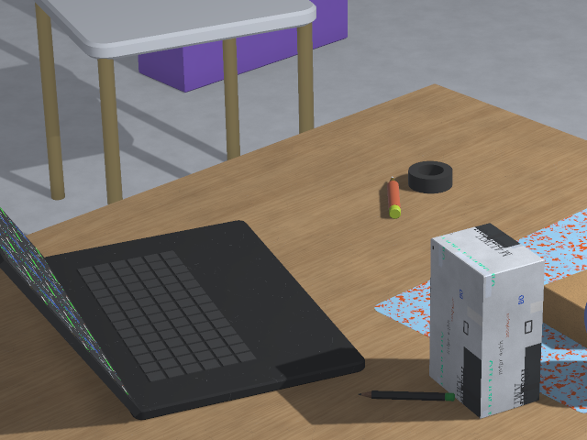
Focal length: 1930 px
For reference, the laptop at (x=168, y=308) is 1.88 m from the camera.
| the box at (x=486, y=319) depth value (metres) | 1.67 |
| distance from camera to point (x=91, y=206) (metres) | 3.54 |
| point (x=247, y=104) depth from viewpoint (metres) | 3.97 |
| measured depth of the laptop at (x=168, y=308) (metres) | 1.88 |
